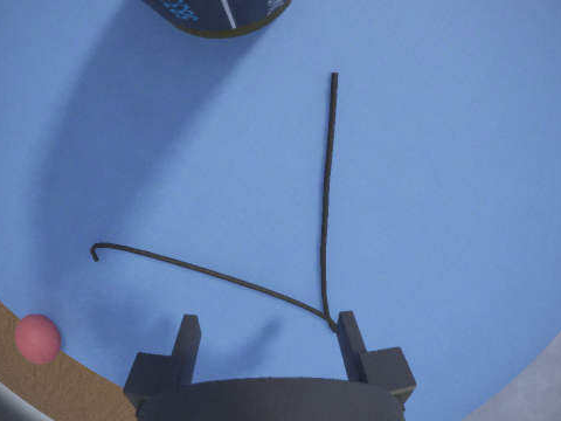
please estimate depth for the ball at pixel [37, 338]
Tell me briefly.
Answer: The camera is 0.132m from the ball at pixel [37, 338].
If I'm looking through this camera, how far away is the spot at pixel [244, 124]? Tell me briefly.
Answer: Roughly 0.12m.
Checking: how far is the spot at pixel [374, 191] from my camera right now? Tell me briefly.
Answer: That's 0.136m.
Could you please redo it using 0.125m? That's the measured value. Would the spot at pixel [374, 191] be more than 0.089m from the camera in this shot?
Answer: yes
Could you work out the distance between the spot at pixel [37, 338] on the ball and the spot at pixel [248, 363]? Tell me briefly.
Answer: It comes to 0.152m.
